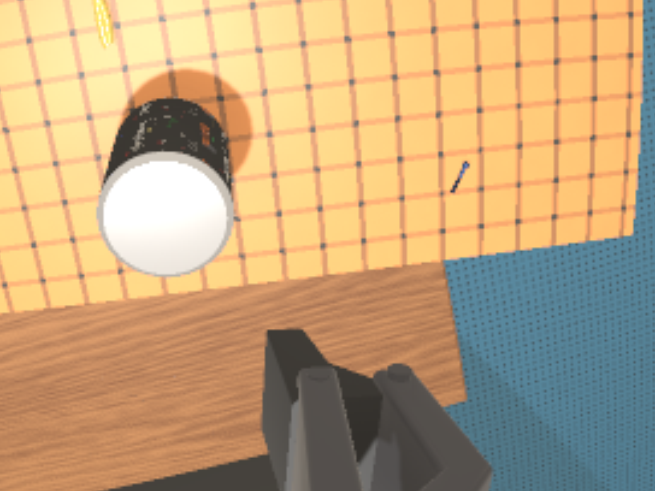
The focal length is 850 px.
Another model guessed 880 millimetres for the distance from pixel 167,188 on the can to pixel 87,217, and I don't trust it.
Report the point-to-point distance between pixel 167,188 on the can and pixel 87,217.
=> 141 millimetres
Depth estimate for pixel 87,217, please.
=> 552 millimetres from the camera.
